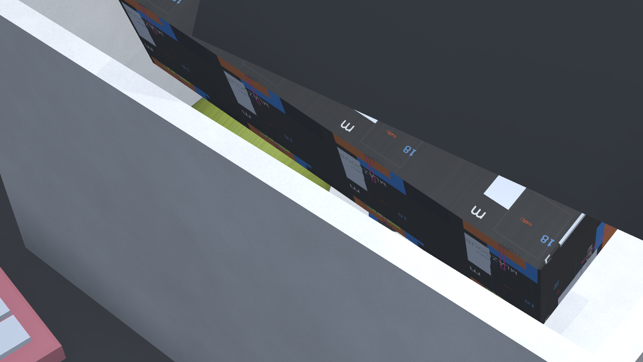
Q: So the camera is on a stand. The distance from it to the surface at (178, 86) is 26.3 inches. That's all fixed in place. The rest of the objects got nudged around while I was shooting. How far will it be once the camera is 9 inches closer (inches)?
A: 17.3
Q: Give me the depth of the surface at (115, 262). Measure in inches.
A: 22.3
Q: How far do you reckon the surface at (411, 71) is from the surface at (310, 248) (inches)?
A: 3.1
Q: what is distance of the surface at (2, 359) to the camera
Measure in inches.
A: 22.8
